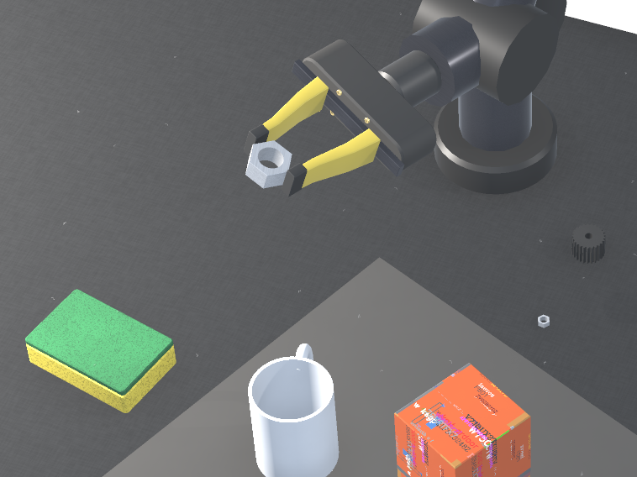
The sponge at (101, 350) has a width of 0.07 m.
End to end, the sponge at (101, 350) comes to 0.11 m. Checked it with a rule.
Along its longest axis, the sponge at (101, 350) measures 0.11 m.
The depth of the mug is 2.09 m.
